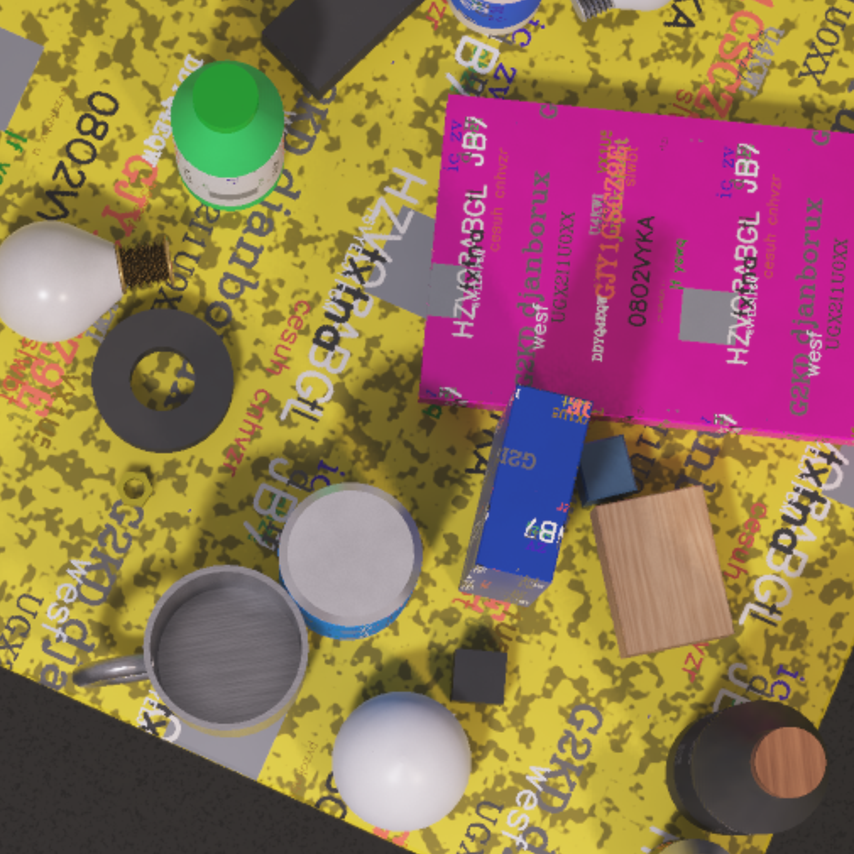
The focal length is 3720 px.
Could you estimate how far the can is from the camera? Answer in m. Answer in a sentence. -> The camera is 1.7 m from the can.
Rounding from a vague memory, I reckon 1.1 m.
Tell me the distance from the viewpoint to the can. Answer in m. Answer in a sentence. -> It's roughly 1.7 m from the lens.
